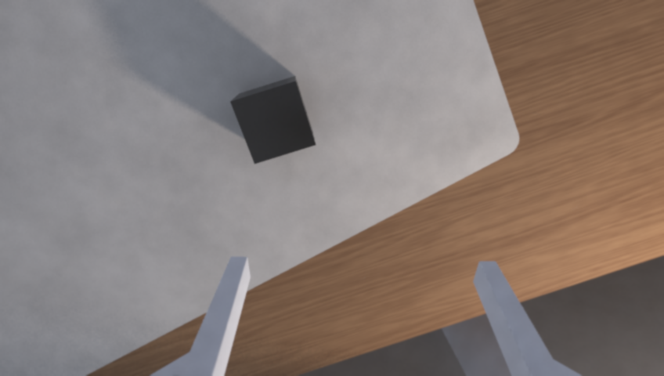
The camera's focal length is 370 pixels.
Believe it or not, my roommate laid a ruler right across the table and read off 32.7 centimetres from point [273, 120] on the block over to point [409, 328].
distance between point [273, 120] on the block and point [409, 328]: 32.7 centimetres.
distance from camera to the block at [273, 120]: 31.1 centimetres.
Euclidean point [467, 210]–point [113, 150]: 37.8 centimetres.
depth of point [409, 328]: 48 centimetres.
